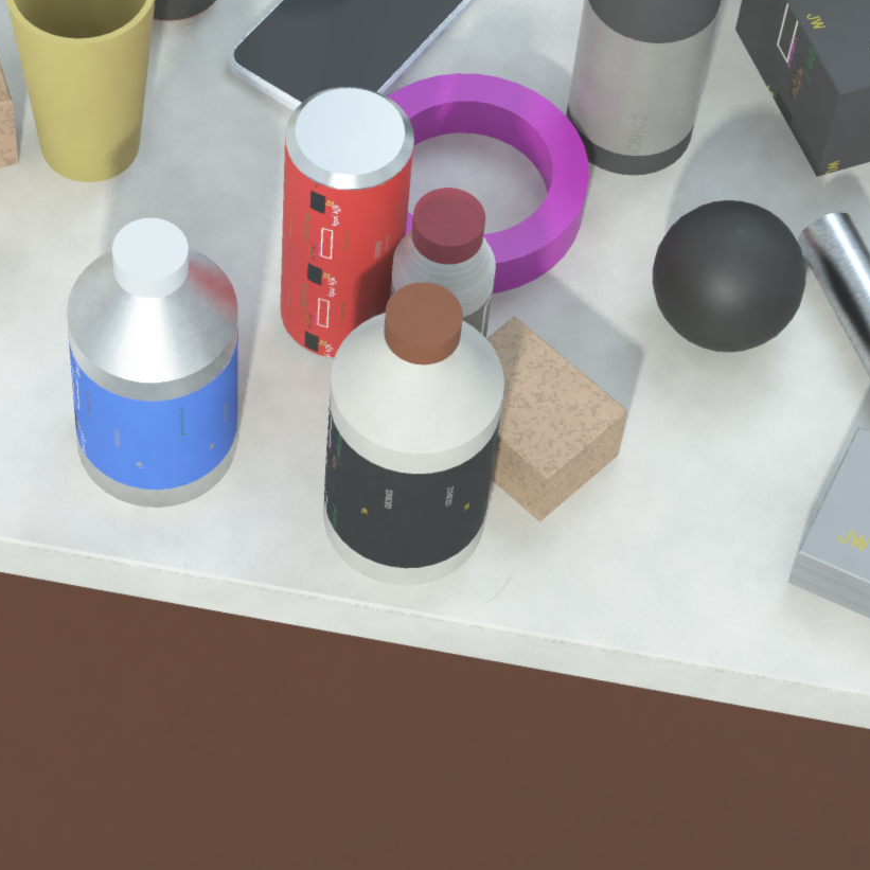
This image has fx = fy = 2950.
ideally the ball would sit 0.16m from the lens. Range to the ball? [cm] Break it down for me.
Physical size ≈ 6.5 cm
Edges: (653, 276), (805, 276)
Apparent size = 805 − 653 = 152 px
Depth = focal length × physical size / apparent size = 2950 × 6.5 / 152 = 126.2 cm
